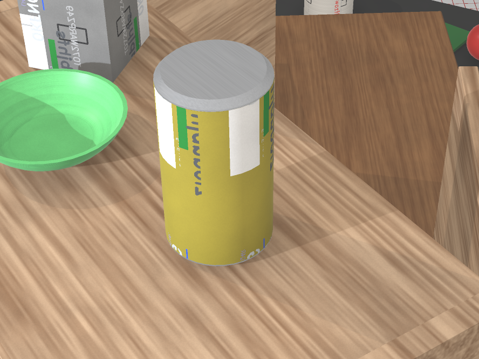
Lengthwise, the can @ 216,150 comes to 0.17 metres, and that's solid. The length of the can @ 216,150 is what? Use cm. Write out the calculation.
Actual size = 17.0 cm, as given
So the length is 17.0 cm.
